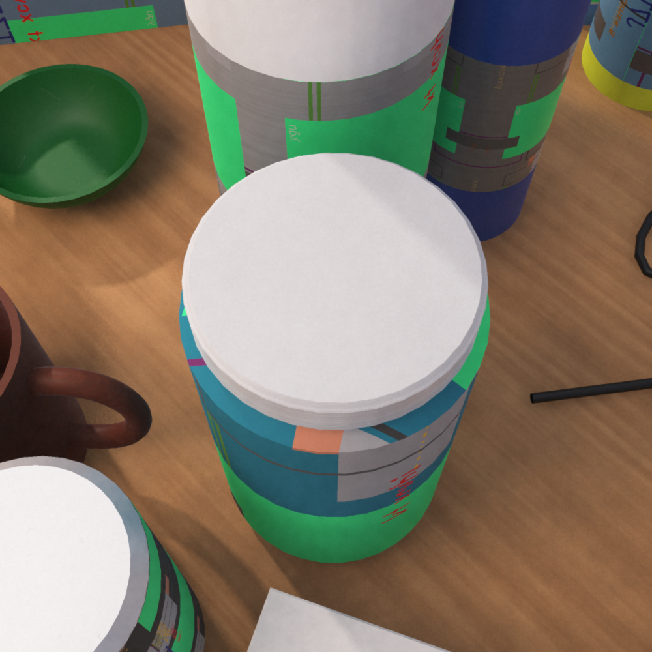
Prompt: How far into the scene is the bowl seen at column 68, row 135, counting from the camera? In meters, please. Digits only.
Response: 0.44

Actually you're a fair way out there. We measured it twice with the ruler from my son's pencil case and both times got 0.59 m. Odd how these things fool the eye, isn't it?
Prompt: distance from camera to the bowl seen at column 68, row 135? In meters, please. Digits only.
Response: 0.59

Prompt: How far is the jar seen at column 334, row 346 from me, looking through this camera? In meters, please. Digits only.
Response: 0.29

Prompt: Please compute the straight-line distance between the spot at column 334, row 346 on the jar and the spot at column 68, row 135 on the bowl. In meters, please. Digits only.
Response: 0.38

